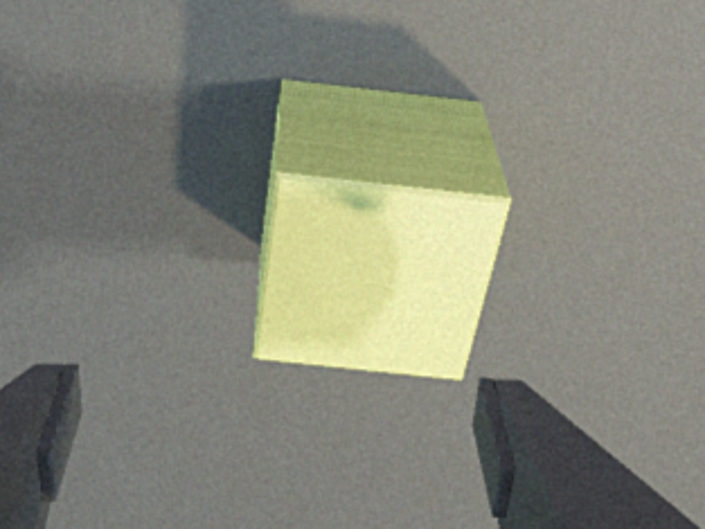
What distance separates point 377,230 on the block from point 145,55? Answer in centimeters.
7.8 centimetres
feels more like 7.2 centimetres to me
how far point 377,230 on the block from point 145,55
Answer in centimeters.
7.8 centimetres
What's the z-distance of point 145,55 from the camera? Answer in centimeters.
26.5 centimetres
